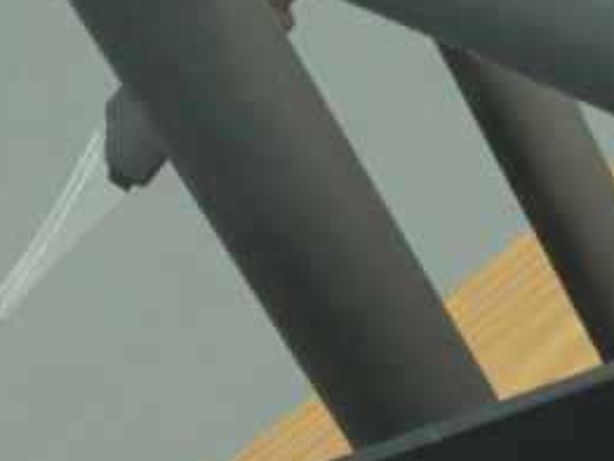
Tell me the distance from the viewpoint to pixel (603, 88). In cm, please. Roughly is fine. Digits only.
104
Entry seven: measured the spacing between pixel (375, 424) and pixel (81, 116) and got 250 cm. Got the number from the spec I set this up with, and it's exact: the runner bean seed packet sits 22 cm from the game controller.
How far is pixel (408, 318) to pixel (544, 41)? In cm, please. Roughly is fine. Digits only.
26
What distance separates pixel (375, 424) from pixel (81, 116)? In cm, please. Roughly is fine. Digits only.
250
